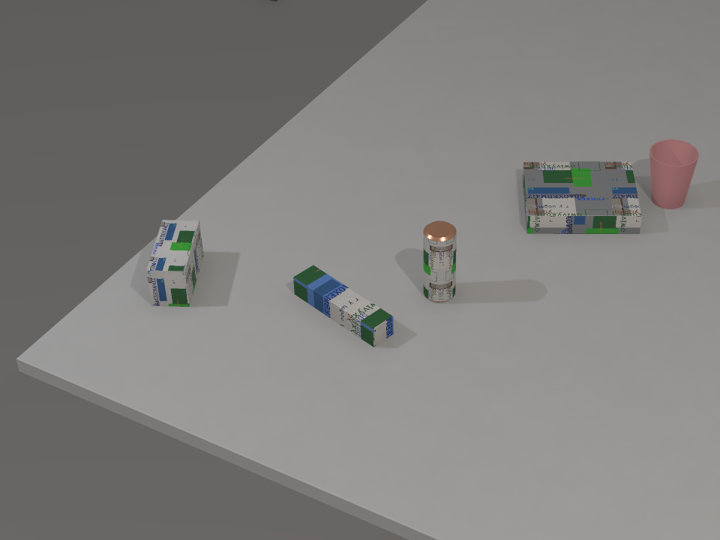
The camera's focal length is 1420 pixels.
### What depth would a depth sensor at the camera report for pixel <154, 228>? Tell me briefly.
Somewhere near 370cm.

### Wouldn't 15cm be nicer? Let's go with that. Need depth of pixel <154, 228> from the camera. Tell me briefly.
Roughly 370cm from the viewpoint.

